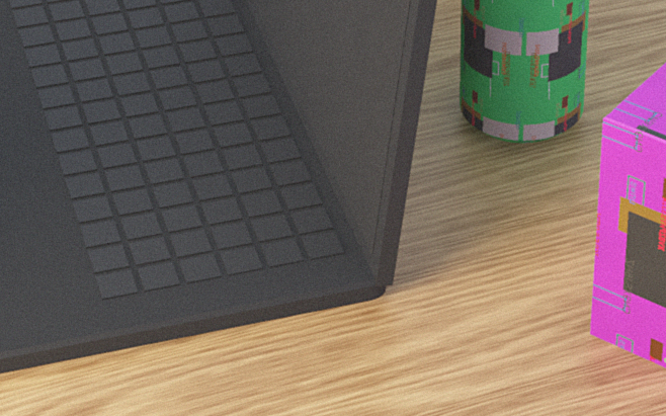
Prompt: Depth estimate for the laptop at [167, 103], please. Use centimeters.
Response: About 114.9 cm

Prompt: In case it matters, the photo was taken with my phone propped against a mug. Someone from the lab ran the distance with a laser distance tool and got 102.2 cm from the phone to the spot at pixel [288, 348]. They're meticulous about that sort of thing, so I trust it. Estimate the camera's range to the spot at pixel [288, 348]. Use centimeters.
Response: 102.2 cm

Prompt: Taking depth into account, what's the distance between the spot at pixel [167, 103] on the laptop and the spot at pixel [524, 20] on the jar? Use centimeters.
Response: About 18.6 cm

